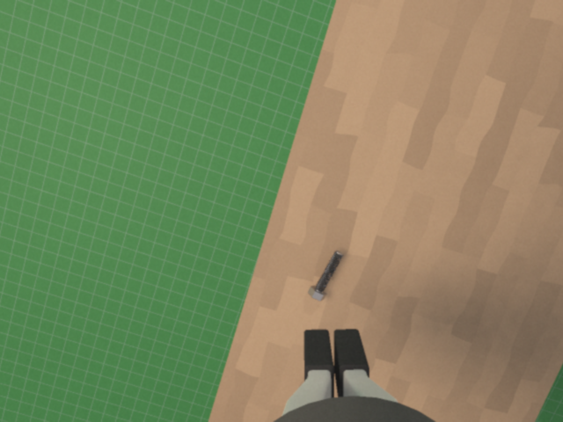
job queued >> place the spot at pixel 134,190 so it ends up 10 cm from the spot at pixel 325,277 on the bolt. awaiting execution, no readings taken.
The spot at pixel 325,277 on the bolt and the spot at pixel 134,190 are 12.1 cm apart.
